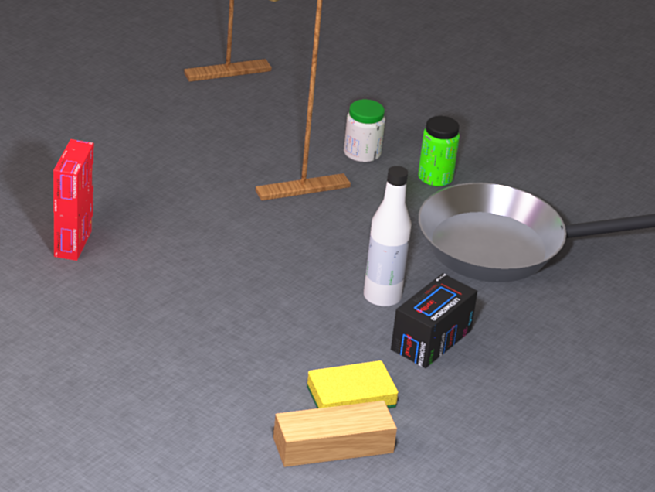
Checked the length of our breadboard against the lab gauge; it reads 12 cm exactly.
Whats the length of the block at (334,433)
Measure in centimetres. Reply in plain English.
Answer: It comes to about 17 cm.
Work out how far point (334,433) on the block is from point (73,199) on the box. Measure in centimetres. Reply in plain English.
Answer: approx 59 cm
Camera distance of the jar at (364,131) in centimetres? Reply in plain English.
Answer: Around 312 cm.
